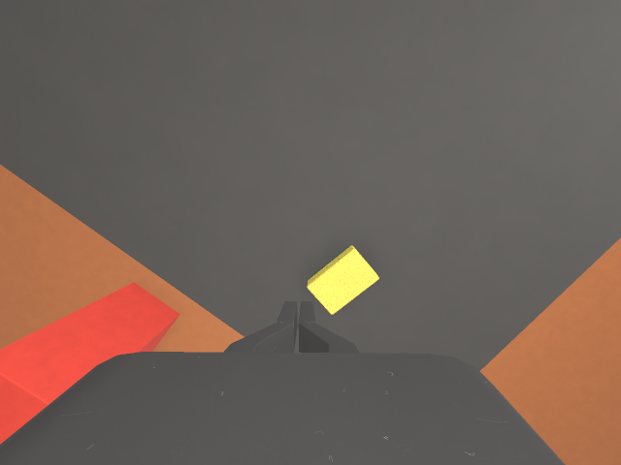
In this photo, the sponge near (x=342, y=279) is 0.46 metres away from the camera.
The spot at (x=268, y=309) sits 0.52 metres from the camera.
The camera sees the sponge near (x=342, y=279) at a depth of 0.46 metres.
